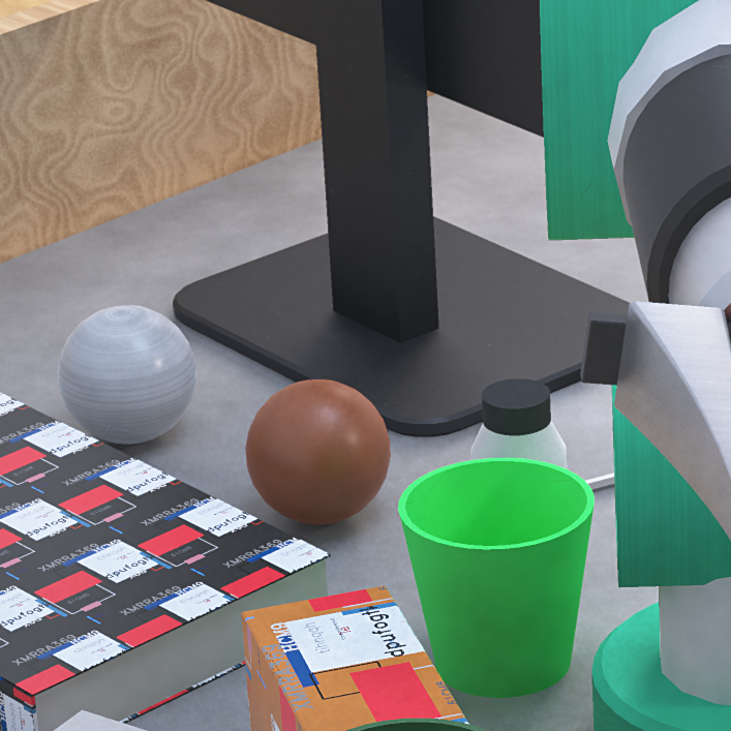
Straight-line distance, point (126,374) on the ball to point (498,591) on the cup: 0.3 meters.
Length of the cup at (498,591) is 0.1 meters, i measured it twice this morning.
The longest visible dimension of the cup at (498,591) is 0.1 meters.
